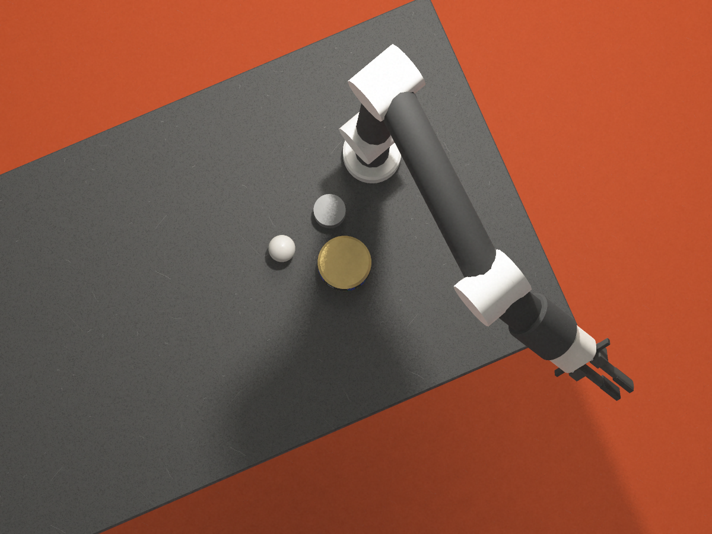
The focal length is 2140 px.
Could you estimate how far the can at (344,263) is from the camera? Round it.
That's 3.4 m.
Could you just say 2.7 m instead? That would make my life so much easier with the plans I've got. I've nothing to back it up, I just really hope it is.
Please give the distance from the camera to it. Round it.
Close to 3.4 m.
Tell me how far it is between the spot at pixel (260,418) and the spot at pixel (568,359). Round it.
Approximately 0.6 m.
